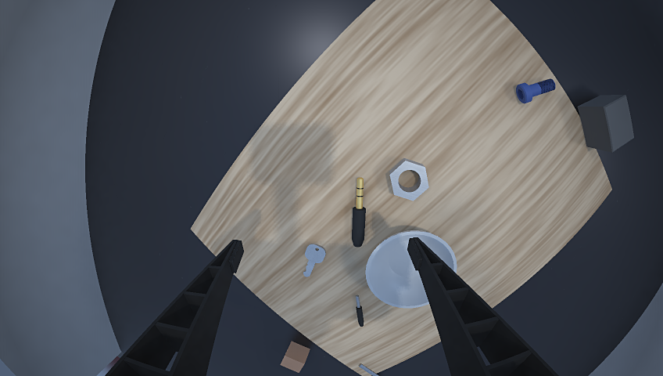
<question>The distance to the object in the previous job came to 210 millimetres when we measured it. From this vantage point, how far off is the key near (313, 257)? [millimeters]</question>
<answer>274 millimetres</answer>
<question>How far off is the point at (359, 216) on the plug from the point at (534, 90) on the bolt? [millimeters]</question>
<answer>209 millimetres</answer>
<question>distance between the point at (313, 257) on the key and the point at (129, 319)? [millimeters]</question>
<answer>593 millimetres</answer>
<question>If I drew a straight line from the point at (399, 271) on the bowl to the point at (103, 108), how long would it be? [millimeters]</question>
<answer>512 millimetres</answer>
